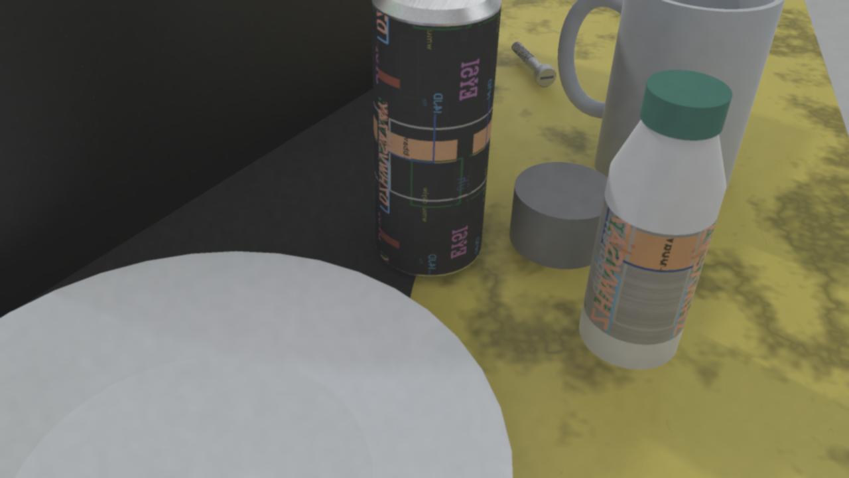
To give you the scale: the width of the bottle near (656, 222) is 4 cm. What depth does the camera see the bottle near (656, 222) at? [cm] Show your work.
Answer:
True size ≈ 4.0 cm, as given
Opposite edges: (603, 202), (712, 234)
Apparent size = √((712 − 603)² + (234 − 202)²) = 114 px
Focal length ≈ 790 px
Distance from the camera = focal length × true size / apparent size = 790 × 4.0 / 114 = 27.7 cm
